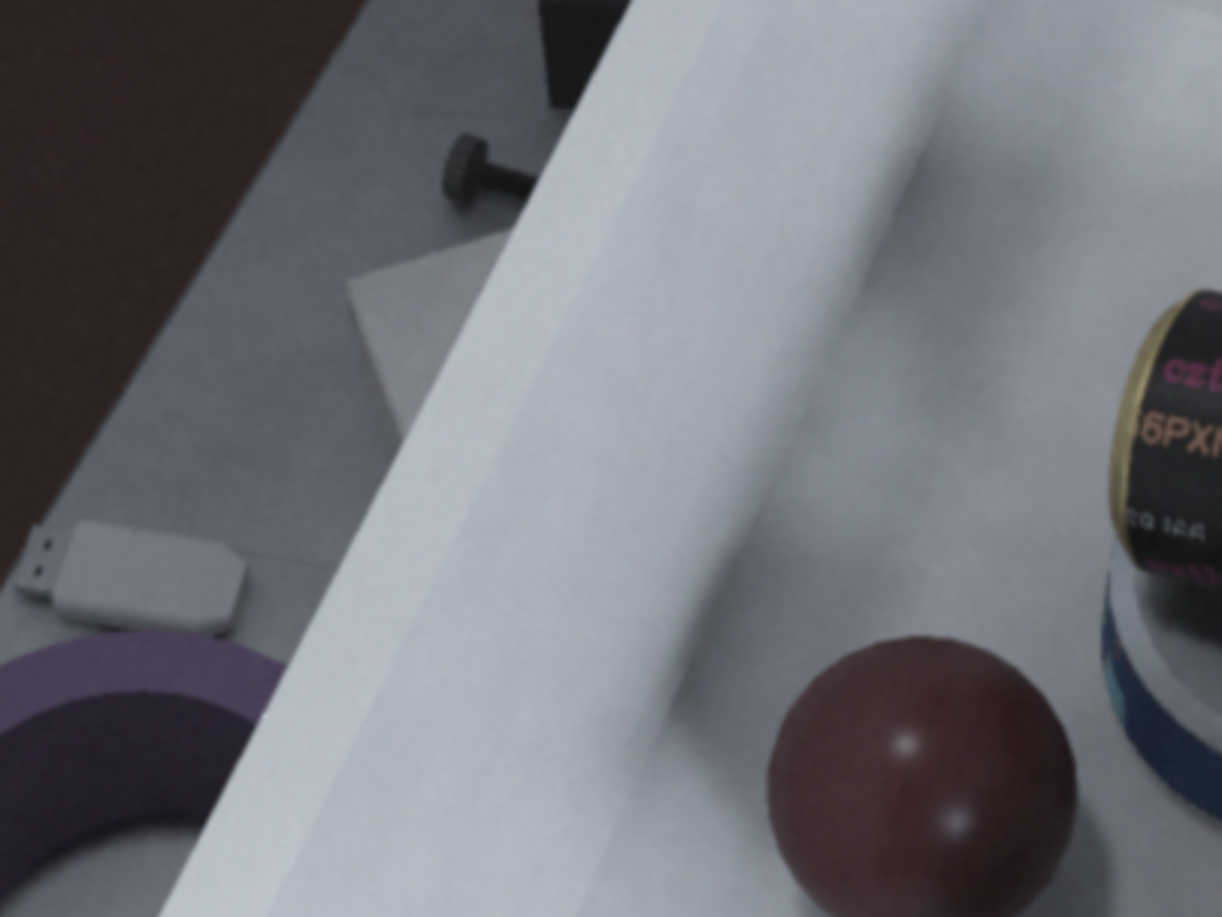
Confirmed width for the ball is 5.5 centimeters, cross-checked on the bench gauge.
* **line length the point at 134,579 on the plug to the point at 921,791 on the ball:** 17.5 centimeters
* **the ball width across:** 5.5 centimeters
